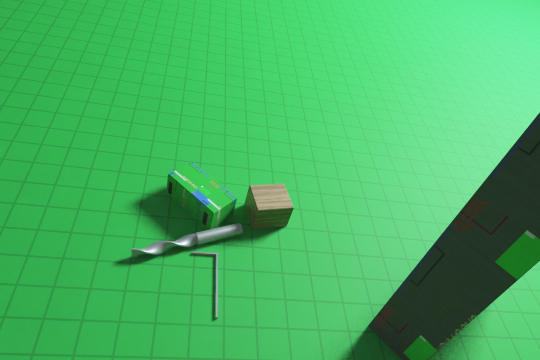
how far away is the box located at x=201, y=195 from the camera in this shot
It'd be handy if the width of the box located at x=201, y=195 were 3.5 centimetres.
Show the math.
Real span ≈ 4.3 cm
Opposite edges: (186, 210), (214, 179)
Apparent span = sqrt((214 - 186)^2 + (210 - 179)^2) = 42 px
Focal length ≈ 440 px
Distance from the camera = focal length * real span / apparent span = 440 * 4.3 / 42 = 45.0 cm
